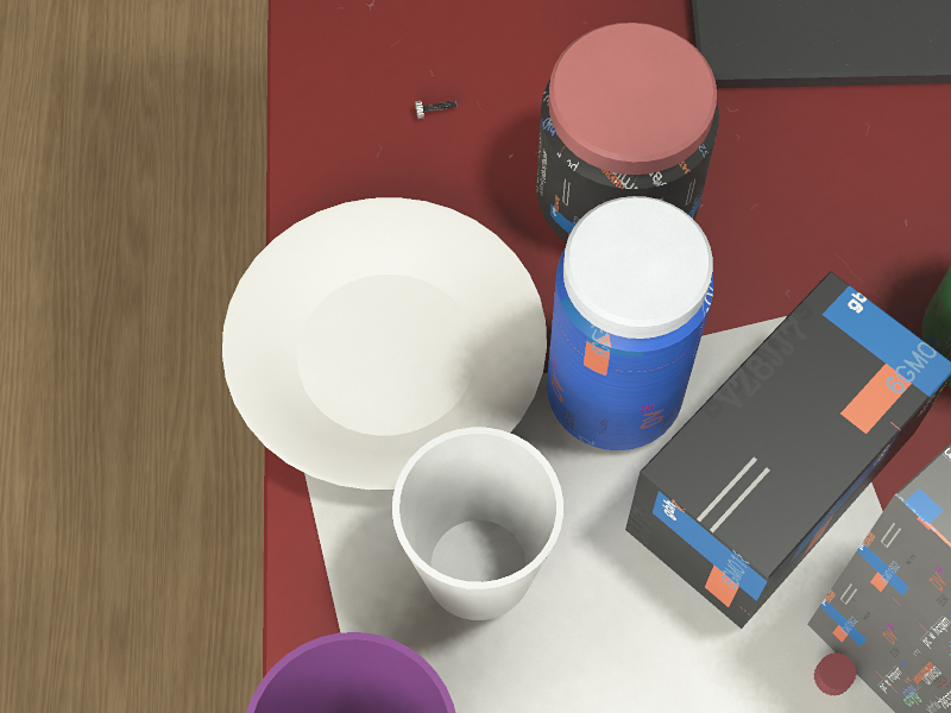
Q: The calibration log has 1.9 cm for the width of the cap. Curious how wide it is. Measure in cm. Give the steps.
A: True span: about 1.9 cm (given)
So the width is 1.9 cm.
